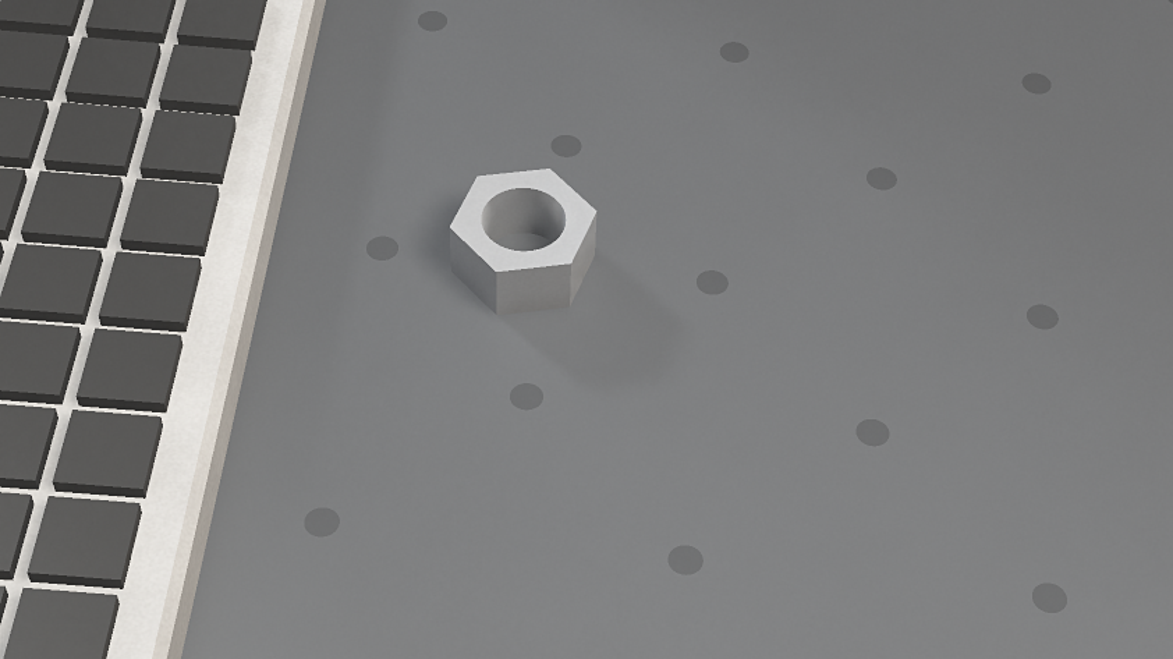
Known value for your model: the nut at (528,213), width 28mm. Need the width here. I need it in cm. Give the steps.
Actual size = 2.8 cm, as given
No estimate is needed, so the answer is 2.8 cm.
